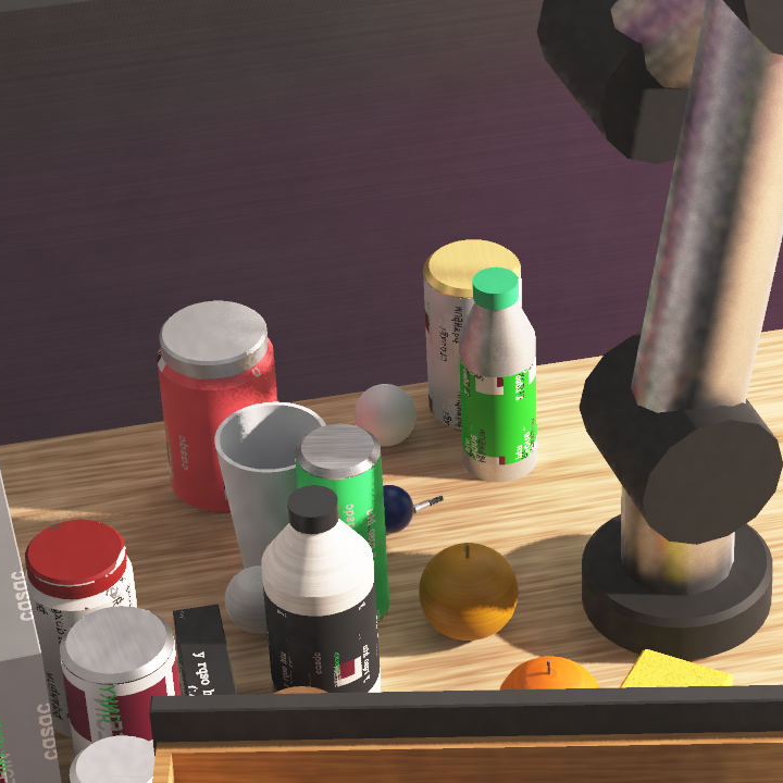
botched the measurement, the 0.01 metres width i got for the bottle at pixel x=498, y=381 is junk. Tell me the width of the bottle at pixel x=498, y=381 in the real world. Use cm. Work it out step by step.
Depth ≈ 198.3 cm
Endpoints: (460, 375), (535, 373)
Span in pixels = √((535 - 460)² + (375 - 373)²) = 75 px
Focal length ≈ 3000 px
True span = depth × span in pixels / focal length = 198.3 × 75 / 3000 = 5.0 cm
